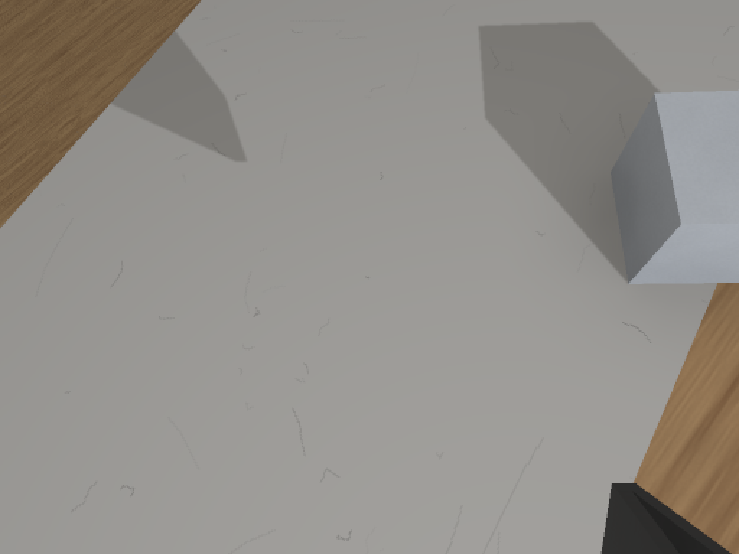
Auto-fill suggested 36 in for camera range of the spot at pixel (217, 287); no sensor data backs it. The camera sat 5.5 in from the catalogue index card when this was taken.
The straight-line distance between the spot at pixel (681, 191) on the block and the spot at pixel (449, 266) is 3 in.
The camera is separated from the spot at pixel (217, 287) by 8.4 in.
